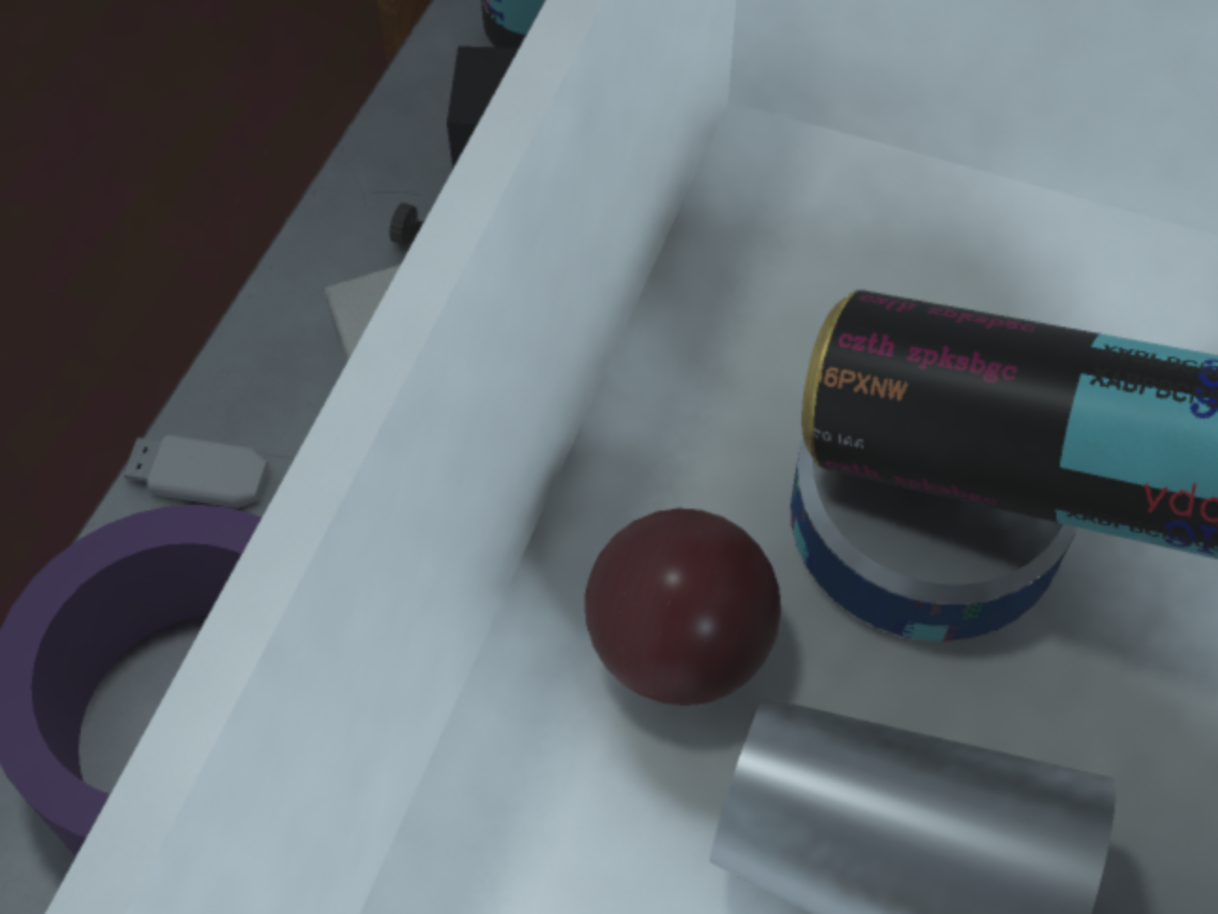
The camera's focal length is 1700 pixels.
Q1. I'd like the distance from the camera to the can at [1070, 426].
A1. 443mm

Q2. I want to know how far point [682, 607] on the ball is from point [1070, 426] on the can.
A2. 113mm

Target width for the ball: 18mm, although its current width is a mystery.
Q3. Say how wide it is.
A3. 55mm

